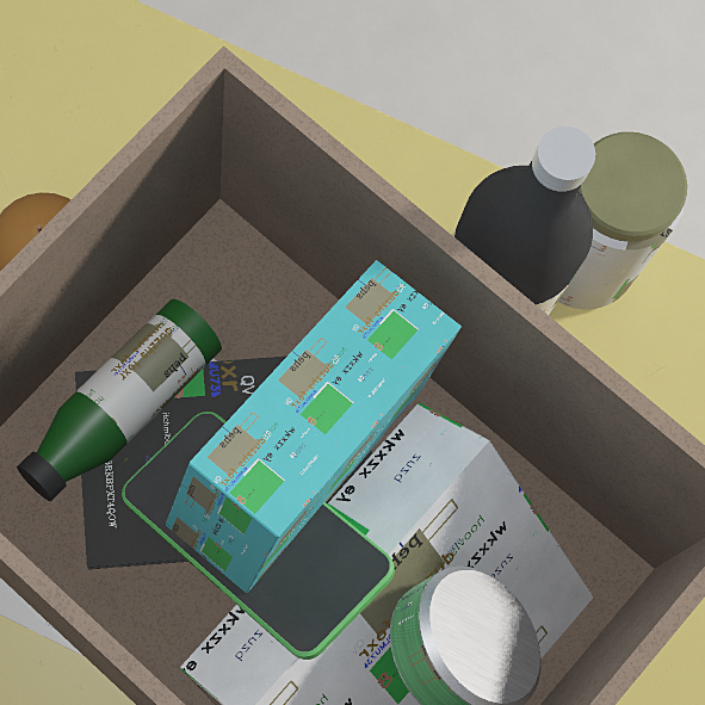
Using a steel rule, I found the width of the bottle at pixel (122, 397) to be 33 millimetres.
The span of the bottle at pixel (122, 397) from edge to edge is 33 millimetres.
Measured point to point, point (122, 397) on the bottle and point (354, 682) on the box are 167 millimetres apart.
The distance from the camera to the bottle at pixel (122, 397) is 827 millimetres.
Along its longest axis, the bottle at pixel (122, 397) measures 111 millimetres.
